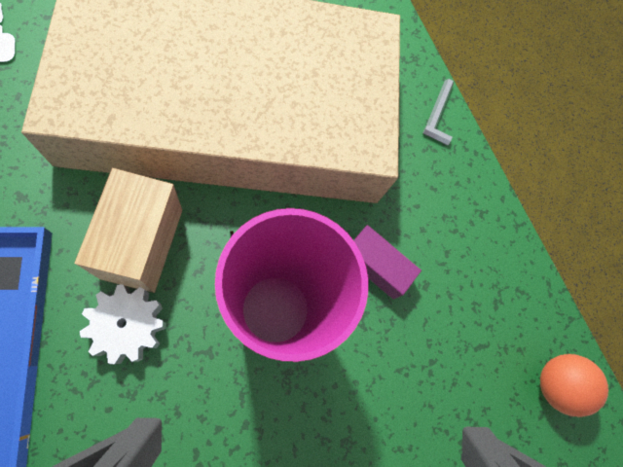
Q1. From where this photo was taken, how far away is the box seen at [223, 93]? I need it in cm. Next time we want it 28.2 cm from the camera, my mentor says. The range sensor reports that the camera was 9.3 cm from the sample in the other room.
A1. ~30.2 cm

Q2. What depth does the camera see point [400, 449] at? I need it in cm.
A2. ~30.6 cm

